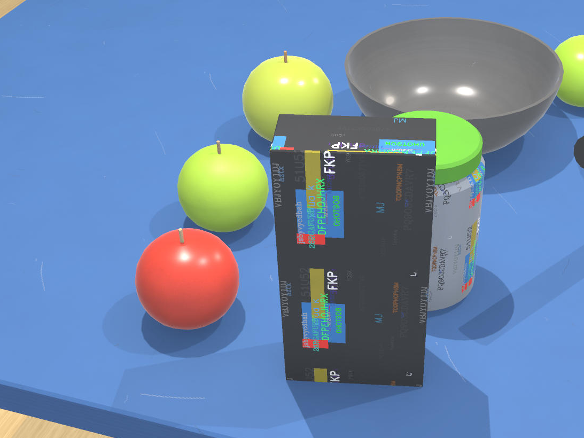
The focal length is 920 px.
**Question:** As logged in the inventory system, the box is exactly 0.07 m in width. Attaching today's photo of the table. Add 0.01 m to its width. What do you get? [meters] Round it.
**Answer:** 0.08

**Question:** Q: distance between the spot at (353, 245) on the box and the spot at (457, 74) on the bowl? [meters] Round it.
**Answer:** 0.32

